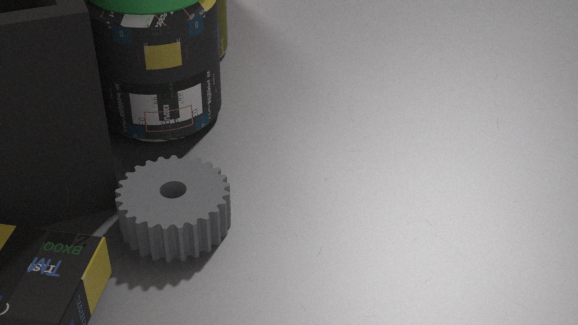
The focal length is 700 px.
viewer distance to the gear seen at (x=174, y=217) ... 35 centimeters
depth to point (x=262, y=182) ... 41 centimeters
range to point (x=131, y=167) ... 42 centimeters
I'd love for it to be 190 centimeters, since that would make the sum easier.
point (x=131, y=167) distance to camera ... 42 centimeters
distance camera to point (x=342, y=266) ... 36 centimeters
